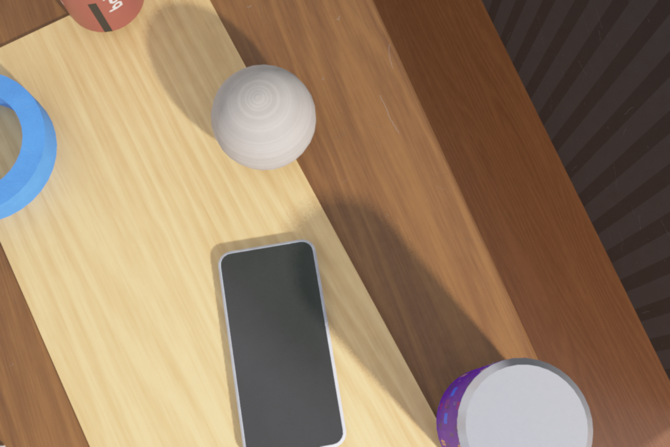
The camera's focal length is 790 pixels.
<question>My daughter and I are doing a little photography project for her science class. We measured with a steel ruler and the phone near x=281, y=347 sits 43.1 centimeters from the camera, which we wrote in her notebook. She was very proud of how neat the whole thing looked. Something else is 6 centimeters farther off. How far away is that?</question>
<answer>49.1 centimeters</answer>
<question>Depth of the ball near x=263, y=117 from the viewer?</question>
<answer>Approx. 40.9 centimeters</answer>
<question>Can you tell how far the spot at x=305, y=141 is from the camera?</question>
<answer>Approx. 42.9 centimeters</answer>
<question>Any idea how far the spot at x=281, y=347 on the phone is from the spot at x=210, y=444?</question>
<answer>Approx. 6.4 centimeters</answer>
